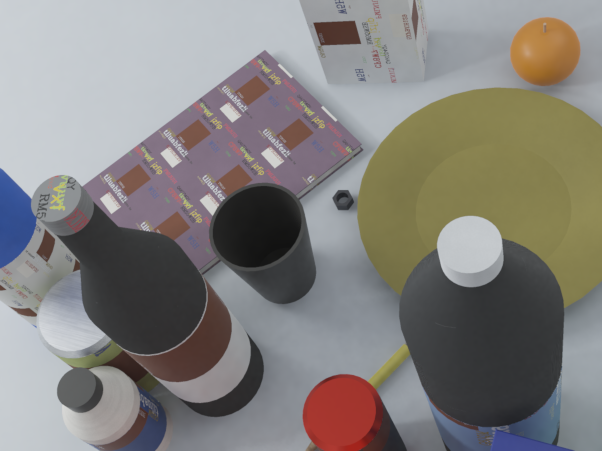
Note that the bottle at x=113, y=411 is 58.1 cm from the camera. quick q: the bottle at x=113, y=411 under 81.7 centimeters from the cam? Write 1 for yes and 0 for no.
1
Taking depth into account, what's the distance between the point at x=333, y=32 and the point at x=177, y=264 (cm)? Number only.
26.8
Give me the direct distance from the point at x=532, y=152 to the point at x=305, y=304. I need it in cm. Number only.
20.3
